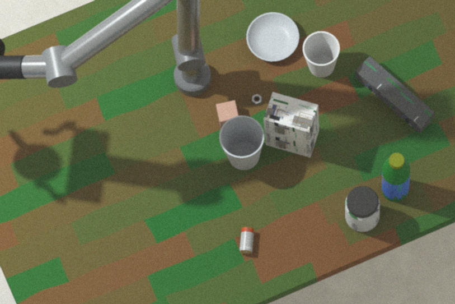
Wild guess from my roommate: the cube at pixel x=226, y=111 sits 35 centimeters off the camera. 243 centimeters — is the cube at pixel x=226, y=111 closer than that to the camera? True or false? False
